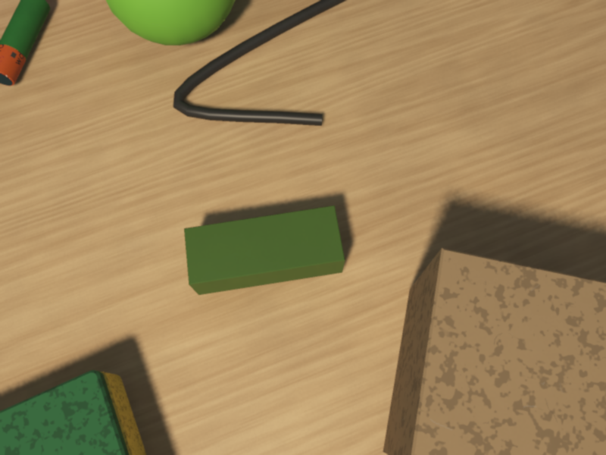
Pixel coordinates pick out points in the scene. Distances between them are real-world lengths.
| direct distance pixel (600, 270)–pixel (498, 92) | 4 inches. |
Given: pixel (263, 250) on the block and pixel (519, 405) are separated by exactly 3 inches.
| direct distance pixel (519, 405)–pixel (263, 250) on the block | 3 inches. |
